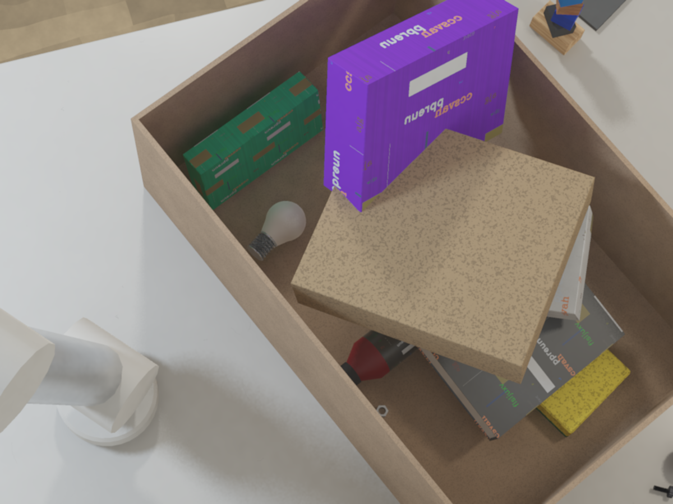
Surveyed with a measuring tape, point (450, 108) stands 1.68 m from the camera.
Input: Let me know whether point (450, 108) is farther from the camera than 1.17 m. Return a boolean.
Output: True
